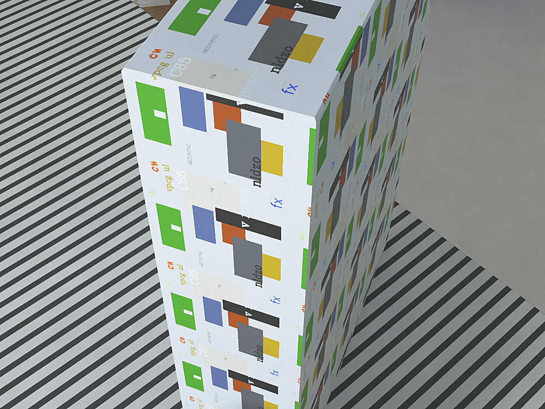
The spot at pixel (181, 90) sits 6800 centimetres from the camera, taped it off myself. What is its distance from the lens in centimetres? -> I think there's been a mix-up: it looks like 22 centimetres, not 6800 centimetres.
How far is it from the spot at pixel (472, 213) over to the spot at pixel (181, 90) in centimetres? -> around 128 centimetres
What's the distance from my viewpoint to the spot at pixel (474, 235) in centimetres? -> around 140 centimetres
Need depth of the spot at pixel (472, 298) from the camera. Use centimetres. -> around 51 centimetres
